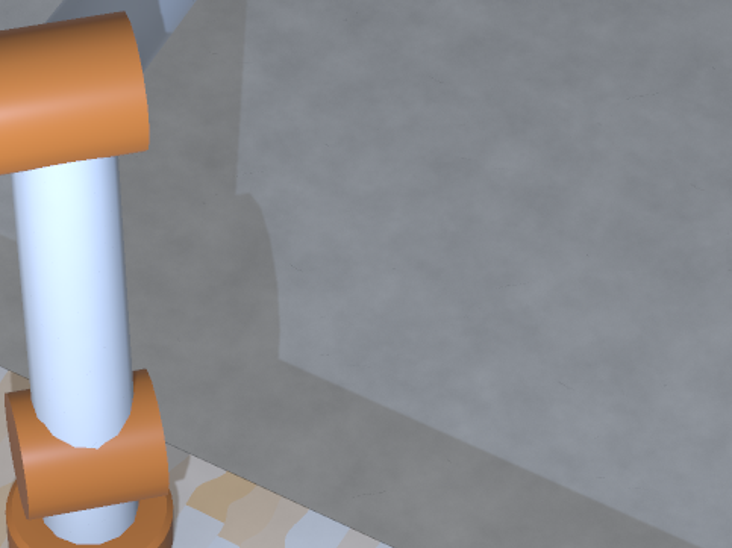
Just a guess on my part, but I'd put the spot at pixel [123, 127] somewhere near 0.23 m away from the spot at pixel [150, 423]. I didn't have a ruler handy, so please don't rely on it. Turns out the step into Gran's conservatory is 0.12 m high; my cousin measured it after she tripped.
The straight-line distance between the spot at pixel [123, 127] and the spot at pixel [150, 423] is 0.25 m.
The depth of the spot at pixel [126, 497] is 2.14 m.
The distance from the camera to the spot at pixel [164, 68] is 3.37 m.
